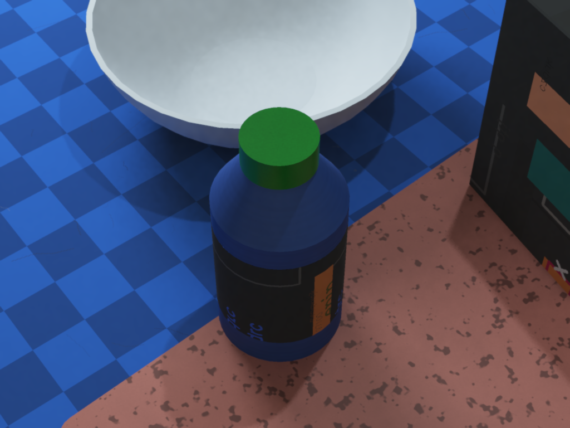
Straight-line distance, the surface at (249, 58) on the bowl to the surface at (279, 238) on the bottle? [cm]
20.3 centimeters
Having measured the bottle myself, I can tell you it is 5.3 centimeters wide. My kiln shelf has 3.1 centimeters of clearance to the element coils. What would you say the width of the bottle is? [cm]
5.3 centimeters
